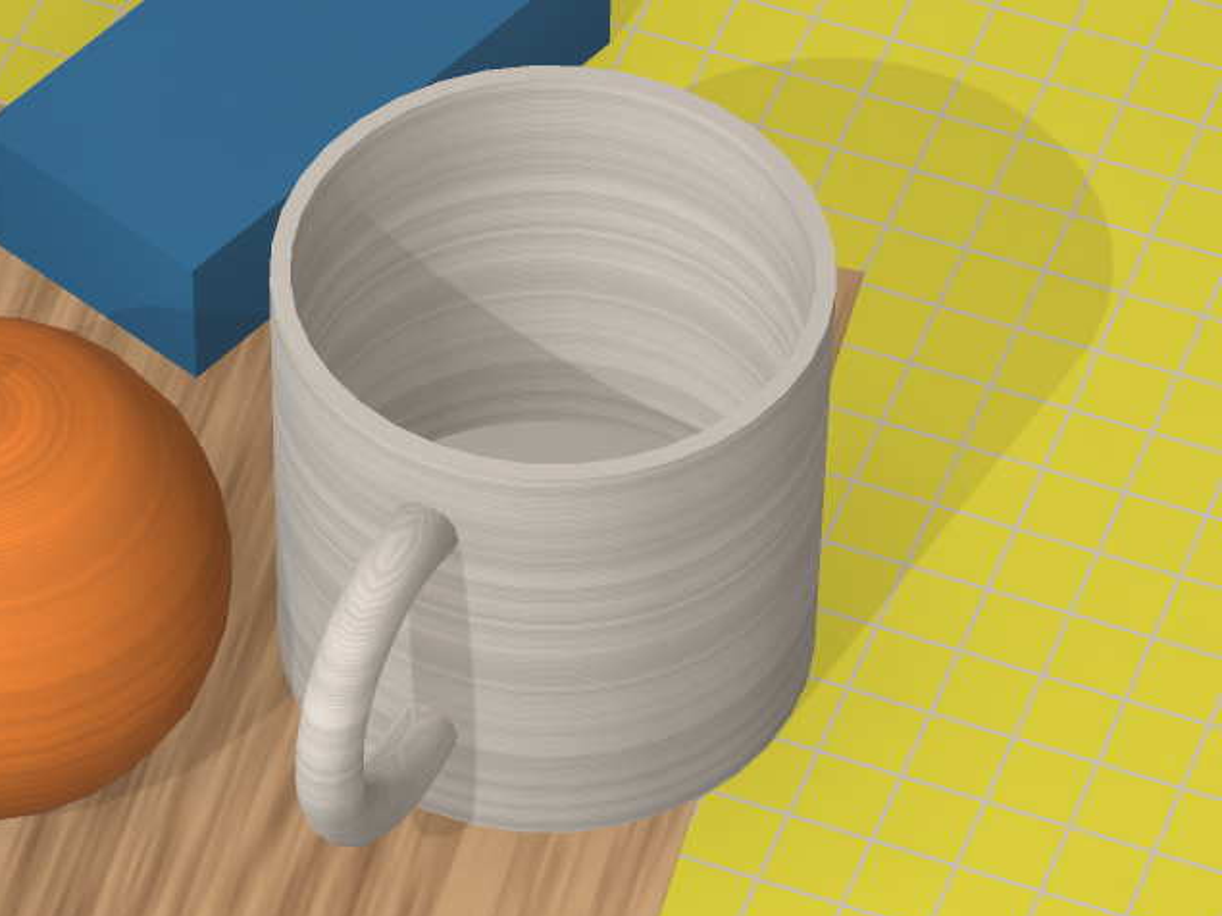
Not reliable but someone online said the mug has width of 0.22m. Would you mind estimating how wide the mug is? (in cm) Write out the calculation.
Depth ≈ 114.9 cm
Endpoints: (273, 460), (826, 447)
Size in the image = √((826 − 273)² + (460 − 447)²) = 553 px
Focal length ≈ 7730 px
Real size = depth × size in the image / focal length = 114.9 × 553 / 7730 = 8.2 cm
